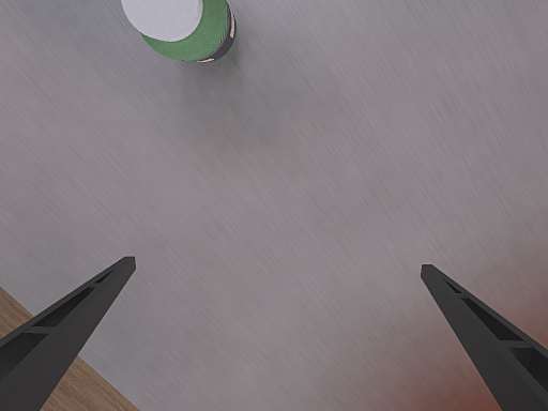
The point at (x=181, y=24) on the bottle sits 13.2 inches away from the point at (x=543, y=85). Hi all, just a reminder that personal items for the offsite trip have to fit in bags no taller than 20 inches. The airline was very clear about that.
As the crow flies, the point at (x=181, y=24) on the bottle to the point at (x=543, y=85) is 13.2 inches.
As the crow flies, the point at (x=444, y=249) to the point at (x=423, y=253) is 0.9 inches.
